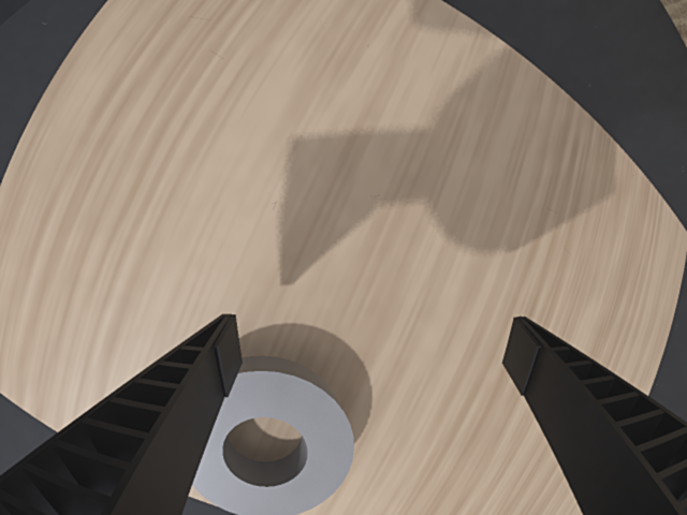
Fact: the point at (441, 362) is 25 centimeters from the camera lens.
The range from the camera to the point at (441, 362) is 25 centimeters.
